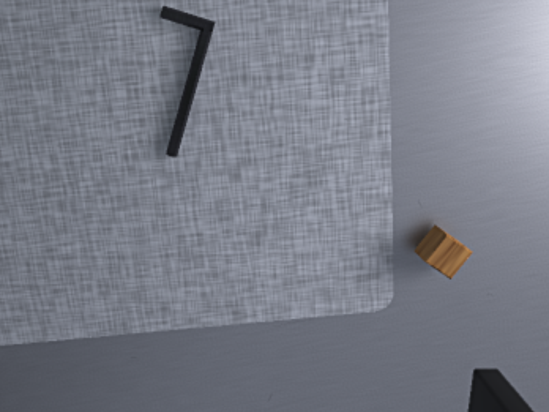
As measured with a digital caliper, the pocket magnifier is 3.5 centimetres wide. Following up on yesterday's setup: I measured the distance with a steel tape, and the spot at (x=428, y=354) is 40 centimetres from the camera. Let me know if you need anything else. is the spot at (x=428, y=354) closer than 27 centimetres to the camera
no
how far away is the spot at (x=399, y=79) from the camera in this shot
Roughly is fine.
The spot at (x=399, y=79) is at a depth of 35 centimetres.
